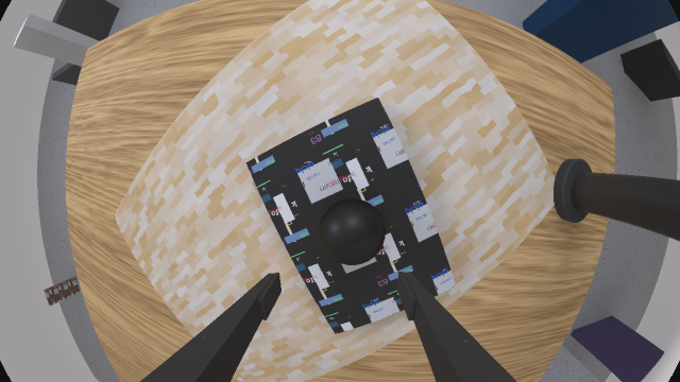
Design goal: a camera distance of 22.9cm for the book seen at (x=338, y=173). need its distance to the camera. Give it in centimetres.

22.3cm.

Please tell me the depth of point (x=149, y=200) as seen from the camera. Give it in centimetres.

26.8cm.

